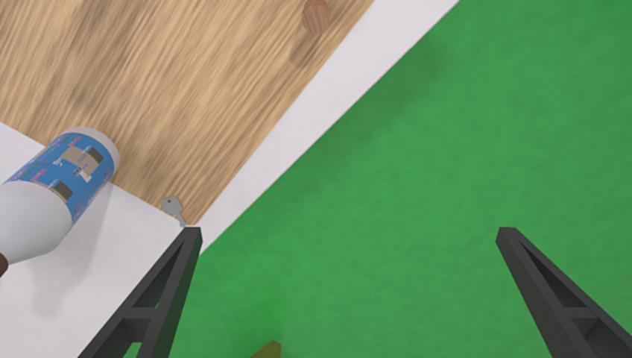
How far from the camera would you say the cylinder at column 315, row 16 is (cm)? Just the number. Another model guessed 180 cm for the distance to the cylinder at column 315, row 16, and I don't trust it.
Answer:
34.8
